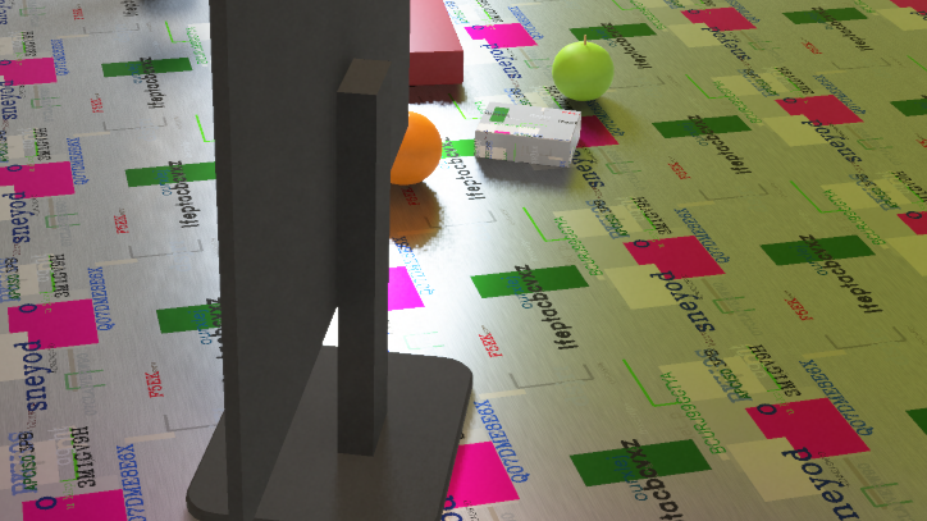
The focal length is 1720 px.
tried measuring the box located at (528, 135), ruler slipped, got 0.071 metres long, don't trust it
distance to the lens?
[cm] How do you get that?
Actual span ≈ 9.5 cm
Opposite edges: (477, 128), (577, 140)
Span in the image = √((577 − 477)² + (140 − 128)²) = 101 px
Distance from the camera = focal length × actual span / span in the image = 1720 × 9.5 / 101 = 161.8 cm
